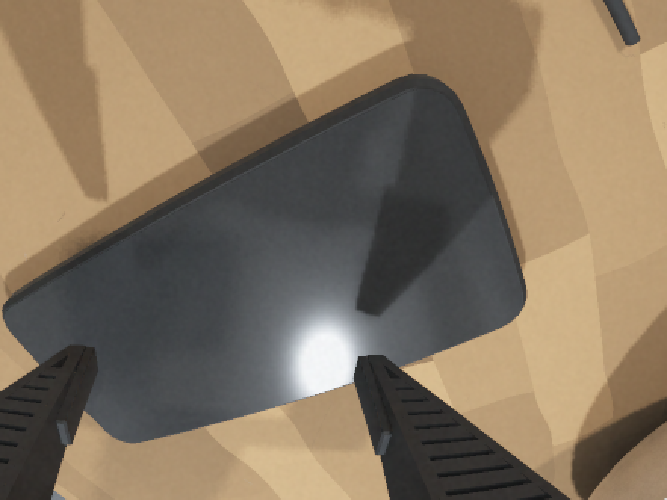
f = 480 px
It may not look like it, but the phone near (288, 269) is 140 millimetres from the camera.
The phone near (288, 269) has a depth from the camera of 140 millimetres.
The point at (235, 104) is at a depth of 126 millimetres.
